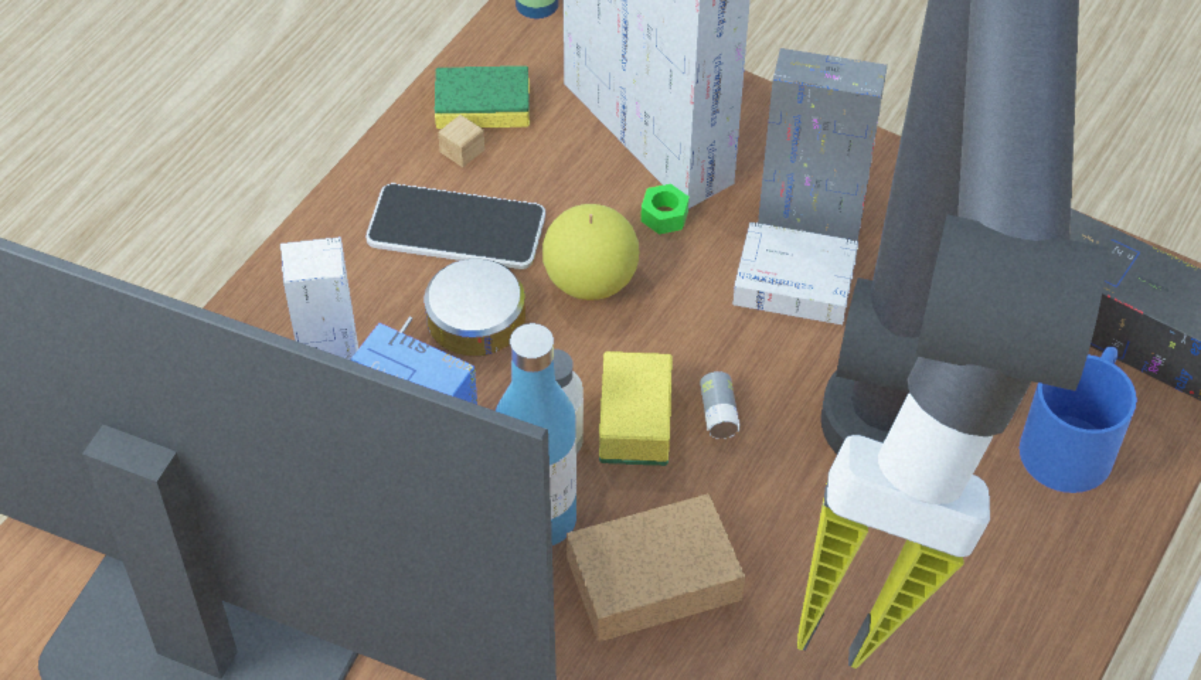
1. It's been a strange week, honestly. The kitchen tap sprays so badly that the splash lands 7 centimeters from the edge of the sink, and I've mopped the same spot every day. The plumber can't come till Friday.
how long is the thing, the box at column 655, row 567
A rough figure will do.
12 centimeters
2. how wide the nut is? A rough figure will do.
4 centimeters
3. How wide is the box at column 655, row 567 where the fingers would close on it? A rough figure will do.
9 centimeters
